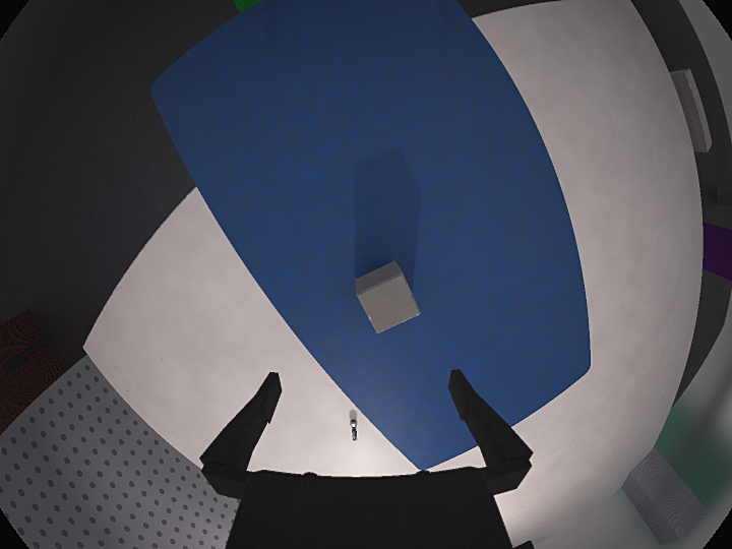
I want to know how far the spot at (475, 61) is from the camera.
The distance from the camera to the spot at (475, 61) is 157 millimeters.
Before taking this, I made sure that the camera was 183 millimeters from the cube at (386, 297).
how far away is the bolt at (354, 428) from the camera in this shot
Along the camera's viewing axis, the bolt at (354, 428) is 257 millimeters out.
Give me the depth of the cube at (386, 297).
The scene depth at the cube at (386, 297) is 183 millimeters.
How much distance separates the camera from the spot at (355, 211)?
The spot at (355, 211) is at a depth of 199 millimeters.
